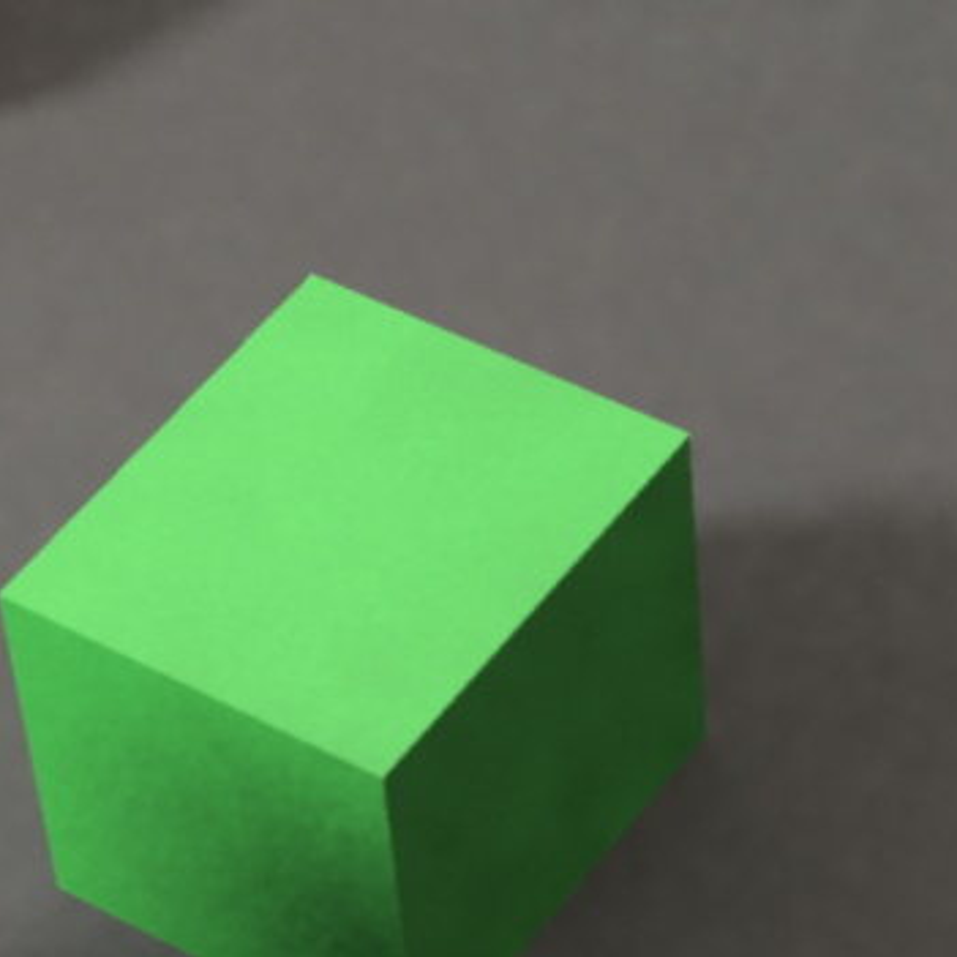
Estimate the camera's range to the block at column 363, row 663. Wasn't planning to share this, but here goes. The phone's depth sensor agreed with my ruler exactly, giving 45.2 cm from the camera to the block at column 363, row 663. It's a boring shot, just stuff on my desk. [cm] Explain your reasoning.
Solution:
Distance: about 45.2 cm (from the question)
There's nothing to calculate: the depth is 45.2 cm.
